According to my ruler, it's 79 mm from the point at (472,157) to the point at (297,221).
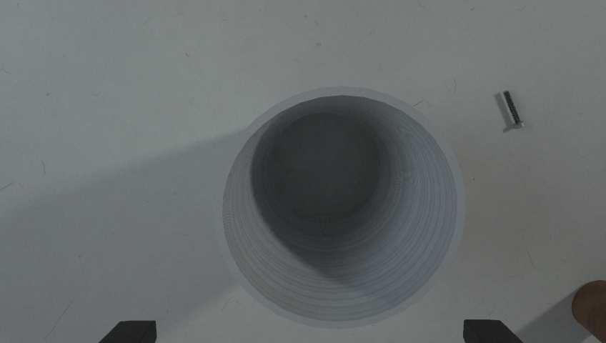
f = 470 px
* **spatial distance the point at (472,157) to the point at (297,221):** 79 mm.
